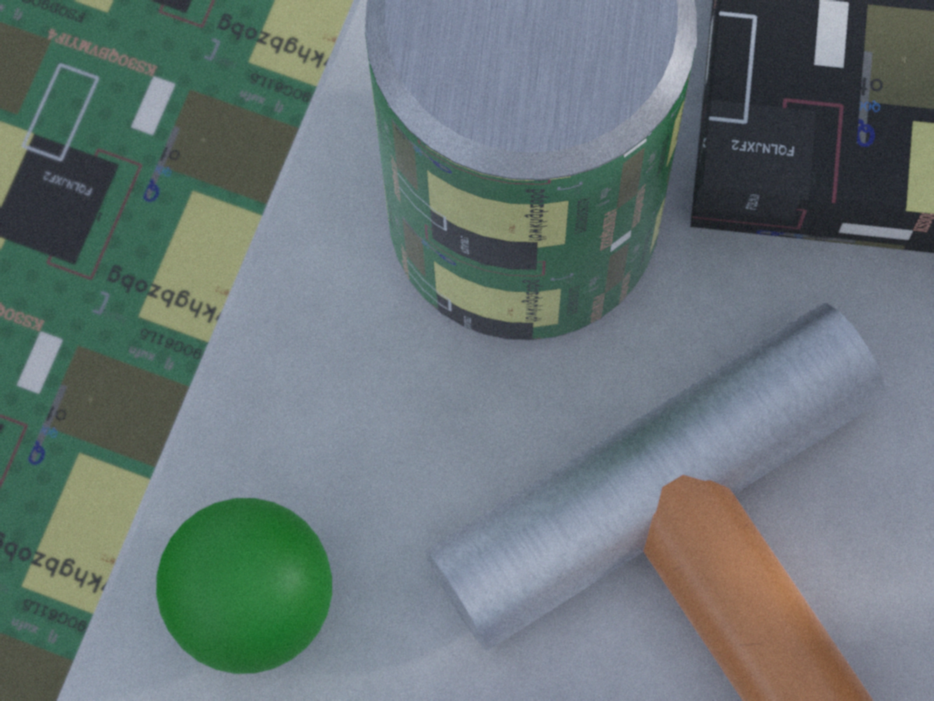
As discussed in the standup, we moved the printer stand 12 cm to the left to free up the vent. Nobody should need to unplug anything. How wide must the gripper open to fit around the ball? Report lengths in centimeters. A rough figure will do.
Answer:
4
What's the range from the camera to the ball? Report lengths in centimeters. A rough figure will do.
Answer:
55
